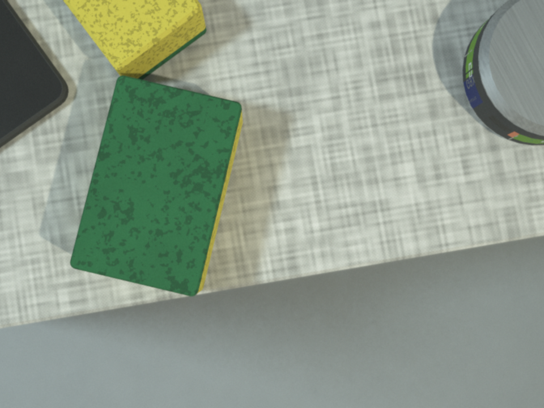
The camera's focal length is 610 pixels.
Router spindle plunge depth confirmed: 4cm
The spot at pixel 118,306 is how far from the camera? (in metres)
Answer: Its depth is about 0.356m.
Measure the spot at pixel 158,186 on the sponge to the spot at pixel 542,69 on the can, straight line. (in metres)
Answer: Looks like 0.217m.
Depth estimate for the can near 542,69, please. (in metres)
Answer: Depth: 0.339m.
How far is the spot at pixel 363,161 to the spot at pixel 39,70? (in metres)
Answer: 0.199m
